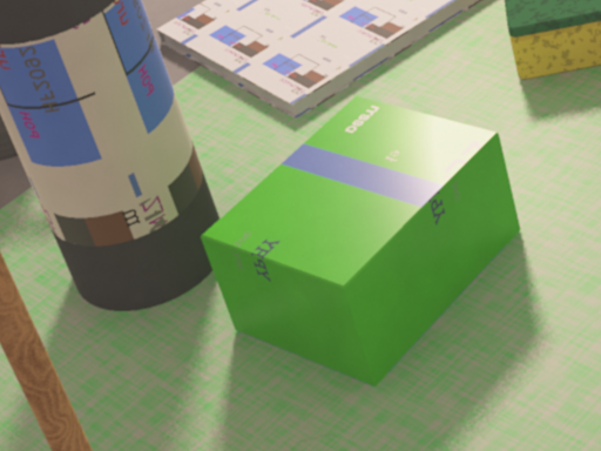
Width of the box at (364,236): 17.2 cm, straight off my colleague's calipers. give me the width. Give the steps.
Physical size ~ 17.2 cm, as given
So the width is 17.2 cm.
